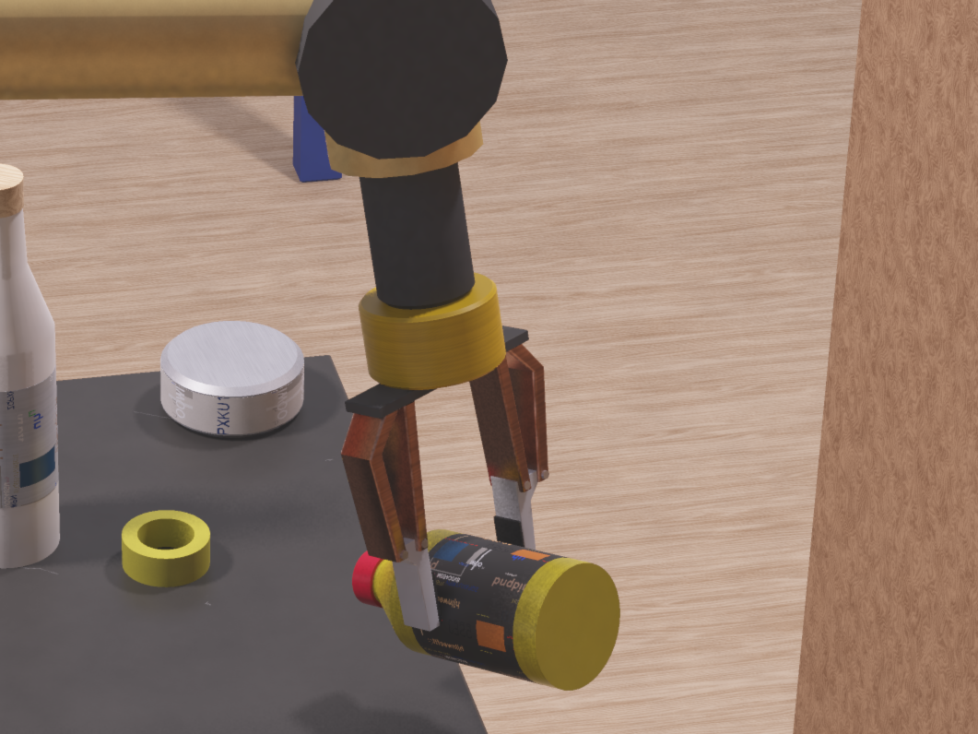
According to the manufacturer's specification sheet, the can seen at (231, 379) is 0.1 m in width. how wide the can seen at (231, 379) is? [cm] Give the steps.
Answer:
True span ≈ 10.0 cm (from the question)
Answer: 10.0 cm
